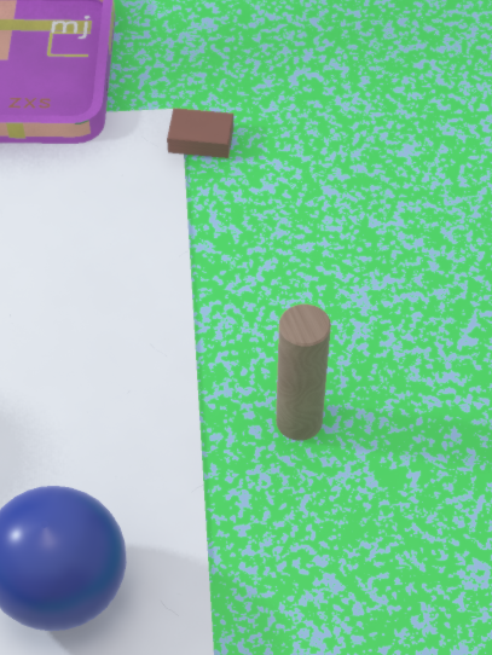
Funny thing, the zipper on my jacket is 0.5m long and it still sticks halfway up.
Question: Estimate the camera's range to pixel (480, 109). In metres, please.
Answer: Somewhere near 0.84m.

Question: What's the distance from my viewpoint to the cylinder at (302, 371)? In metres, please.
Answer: Looks like 0.65m.

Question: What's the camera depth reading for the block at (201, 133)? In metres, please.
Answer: The block at (201, 133) sits about 0.81m away.

